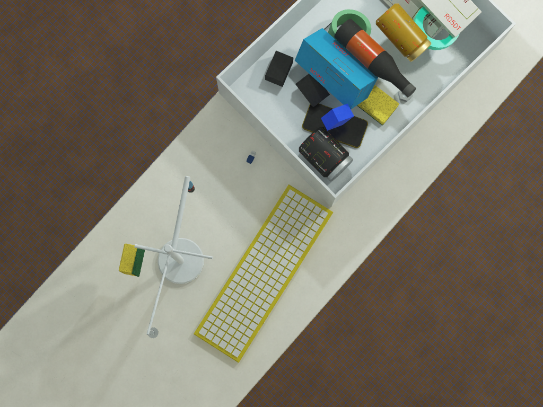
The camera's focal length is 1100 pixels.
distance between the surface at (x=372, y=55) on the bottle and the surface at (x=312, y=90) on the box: 0.19 m
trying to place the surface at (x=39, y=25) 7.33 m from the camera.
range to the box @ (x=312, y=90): 2.71 m
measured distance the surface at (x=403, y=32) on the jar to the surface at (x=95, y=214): 1.22 m
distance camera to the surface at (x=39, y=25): 3.43 m
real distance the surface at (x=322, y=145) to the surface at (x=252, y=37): 0.88 m
